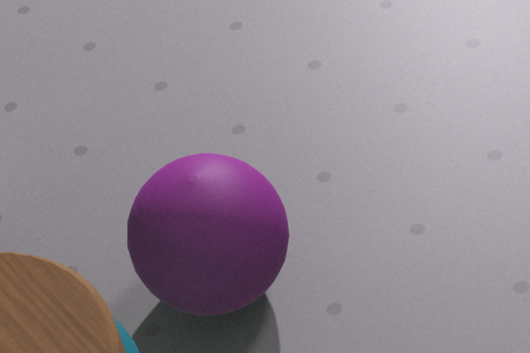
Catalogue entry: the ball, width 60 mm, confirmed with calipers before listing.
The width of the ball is 60 mm.
